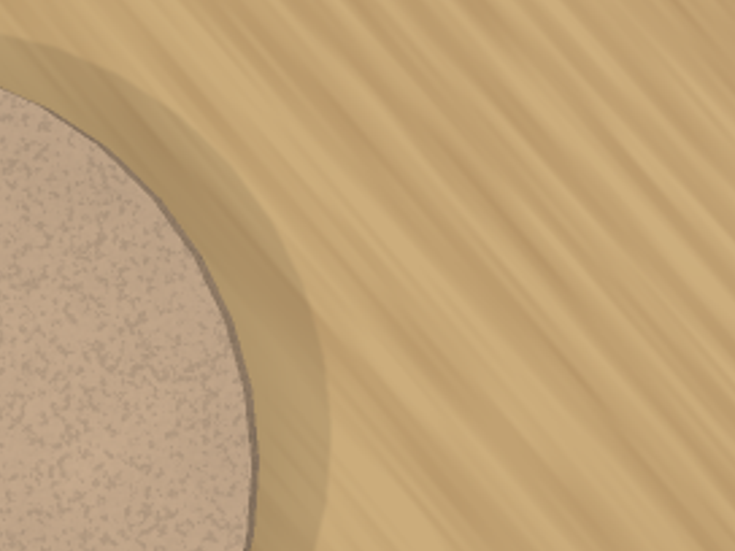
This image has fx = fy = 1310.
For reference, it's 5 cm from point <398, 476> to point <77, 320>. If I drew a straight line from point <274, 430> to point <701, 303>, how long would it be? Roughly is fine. approximately 6 cm
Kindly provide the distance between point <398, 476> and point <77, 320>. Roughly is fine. 5 cm
